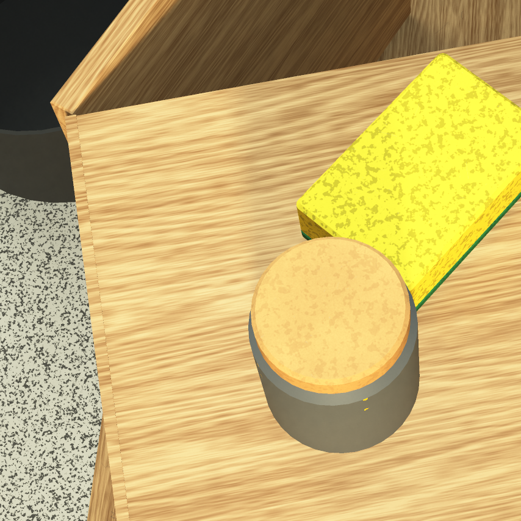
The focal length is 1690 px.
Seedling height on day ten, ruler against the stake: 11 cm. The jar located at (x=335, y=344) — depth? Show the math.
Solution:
Physical size: about 7.2 cm
Edges: (257, 367), (417, 321)
Apparent size = sqrt((417 - 257)^2 + (367 - 321)^2) = 166 px
Distance from the camera = focal length * physical size / apparent size = 1690 * 7.2 / 166 = 73.3 cm
